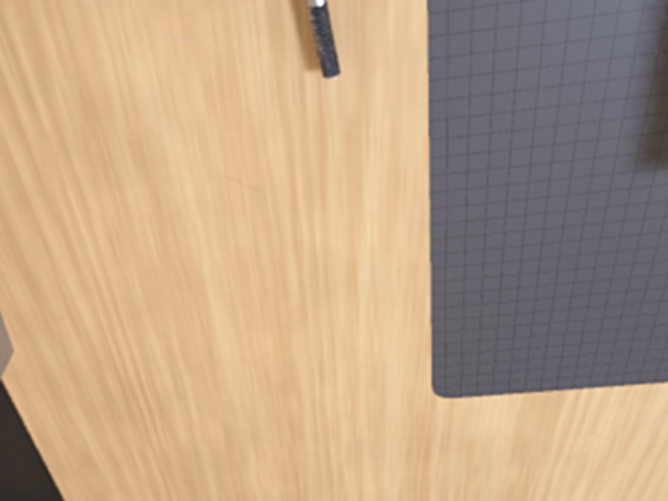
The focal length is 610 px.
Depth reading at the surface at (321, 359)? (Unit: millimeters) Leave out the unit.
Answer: 356
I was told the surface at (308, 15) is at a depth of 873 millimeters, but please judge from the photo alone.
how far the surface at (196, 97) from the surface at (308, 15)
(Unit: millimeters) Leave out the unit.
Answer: 58
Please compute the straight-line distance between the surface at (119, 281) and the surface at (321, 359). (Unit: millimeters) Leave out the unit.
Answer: 122
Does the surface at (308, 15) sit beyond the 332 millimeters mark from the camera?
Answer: No.
